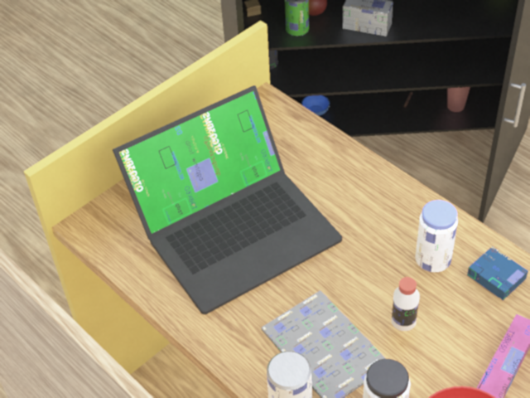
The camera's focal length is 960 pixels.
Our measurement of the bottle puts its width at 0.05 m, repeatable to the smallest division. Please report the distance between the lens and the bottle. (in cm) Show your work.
Physical size ≈ 5.0 cm (as stated)
Edges: (392, 302), (417, 305)
Apparent size = sqrt((417 - 392)^2 + (305 - 302)^2) = 25 px
Depth = focal length * physical size / apparent size = 960 * 5.0 / 25 = 192.0 cm
